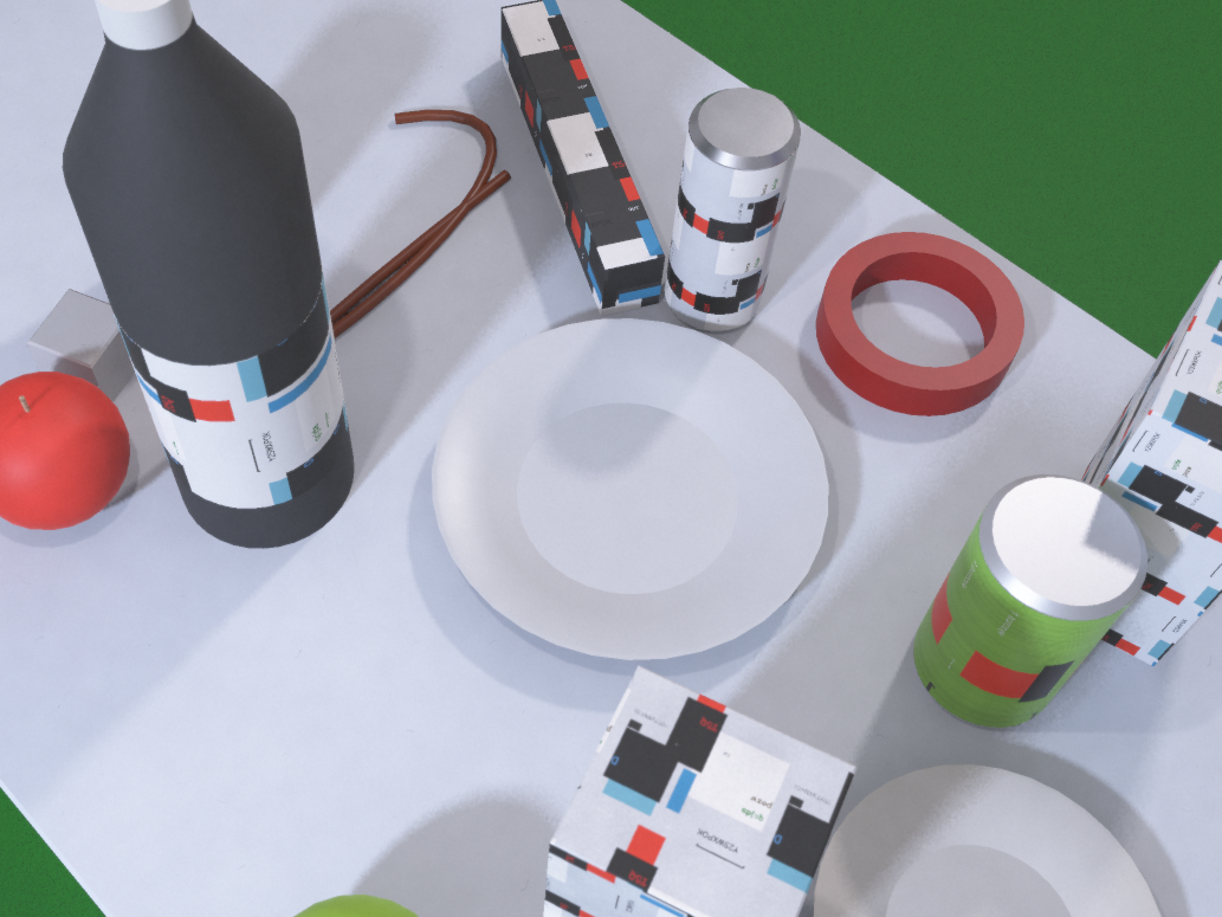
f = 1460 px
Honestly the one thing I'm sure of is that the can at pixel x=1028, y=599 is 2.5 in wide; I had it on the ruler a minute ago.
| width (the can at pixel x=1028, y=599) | 2.5 in |
